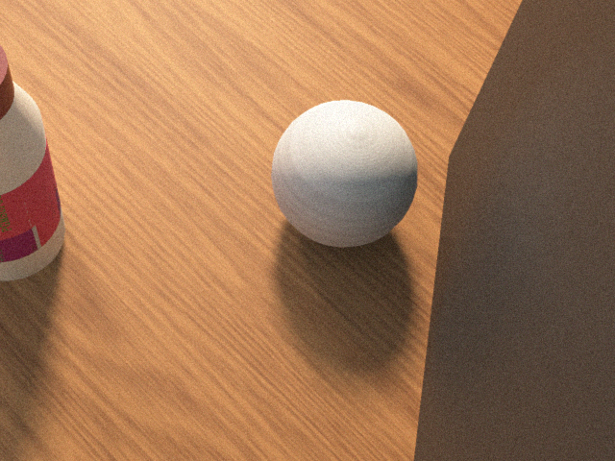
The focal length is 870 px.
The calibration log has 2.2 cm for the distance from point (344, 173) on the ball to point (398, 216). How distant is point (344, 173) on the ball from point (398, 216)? 2.2 cm
